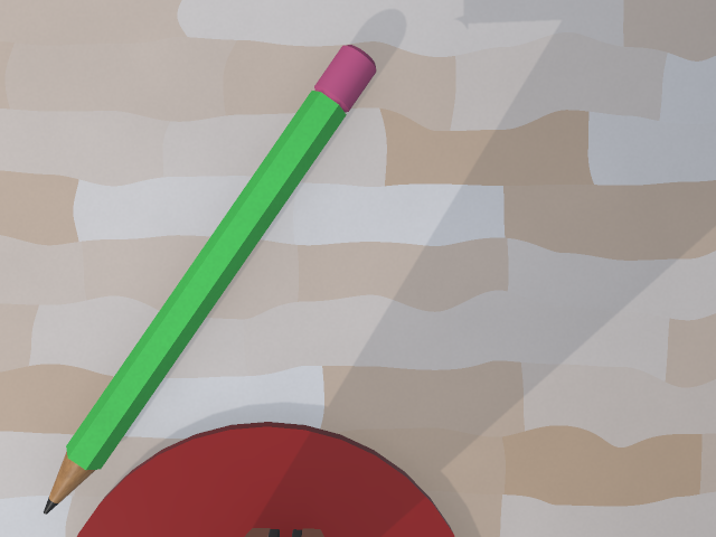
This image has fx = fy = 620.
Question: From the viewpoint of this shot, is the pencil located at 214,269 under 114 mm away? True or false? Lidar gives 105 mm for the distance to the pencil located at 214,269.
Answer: True

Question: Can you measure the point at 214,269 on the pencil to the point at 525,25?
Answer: 71 mm

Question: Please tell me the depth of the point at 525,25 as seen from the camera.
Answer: 115 mm

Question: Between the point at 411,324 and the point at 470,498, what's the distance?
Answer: 35 mm

